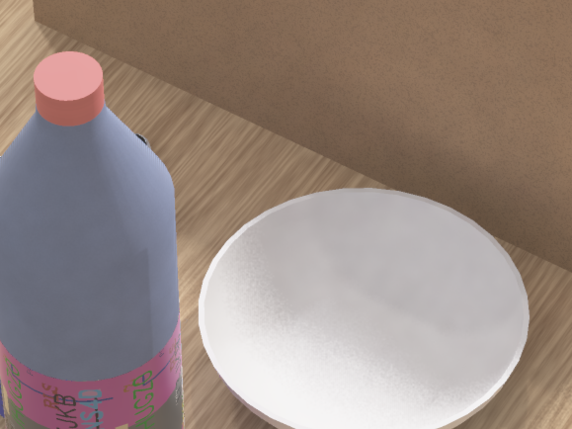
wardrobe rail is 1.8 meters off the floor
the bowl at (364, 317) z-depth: 1.62 meters
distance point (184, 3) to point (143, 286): 0.36 meters
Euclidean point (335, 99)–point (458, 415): 0.23 meters
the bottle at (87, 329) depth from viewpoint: 1.37 meters
